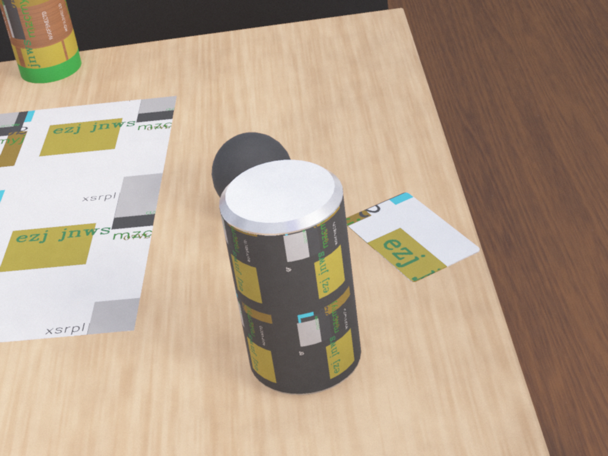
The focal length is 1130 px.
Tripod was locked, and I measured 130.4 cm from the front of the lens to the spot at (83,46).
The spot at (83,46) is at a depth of 130.4 cm.
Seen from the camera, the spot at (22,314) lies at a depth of 72.9 cm.
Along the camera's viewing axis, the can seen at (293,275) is 58.5 cm out.
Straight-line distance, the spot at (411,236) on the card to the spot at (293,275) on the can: 18.2 cm.
